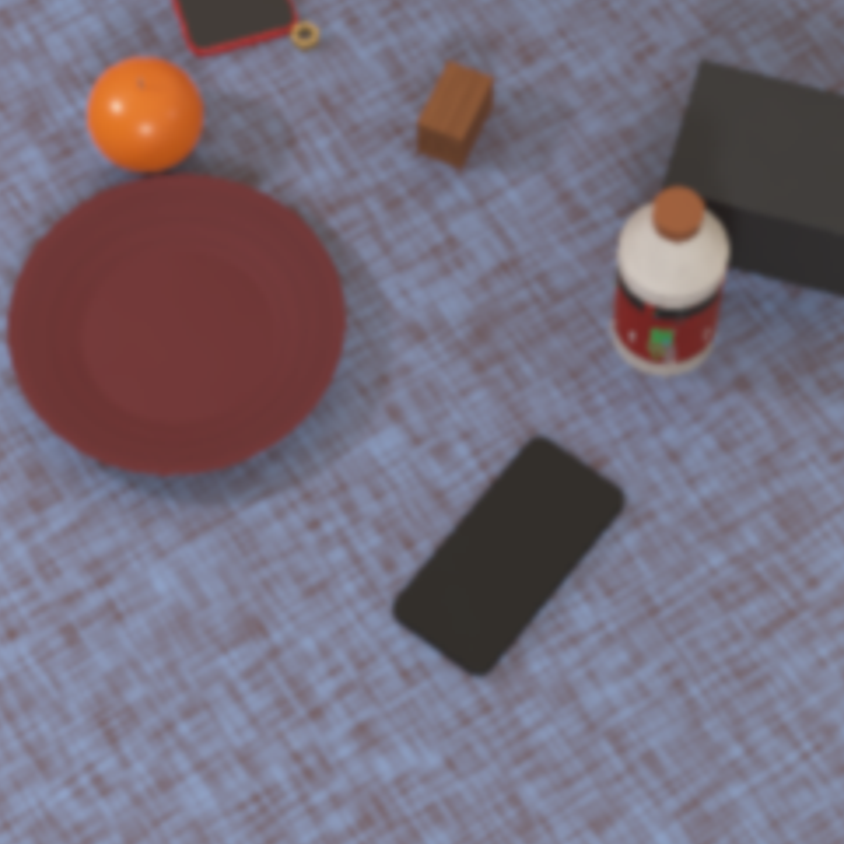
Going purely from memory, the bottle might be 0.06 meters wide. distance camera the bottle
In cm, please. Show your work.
Physical span ≈ 6.0 cm
Opposite edges: (619, 273), (719, 288)
Span in pixels = √((719 − 619)² + (288 − 273)²) = 101 px
Focal length ≈ 3440 px
Distance from the camera = focal length × physical span / span in pixels = 3440 × 6.0 / 101 = 204.4 cm
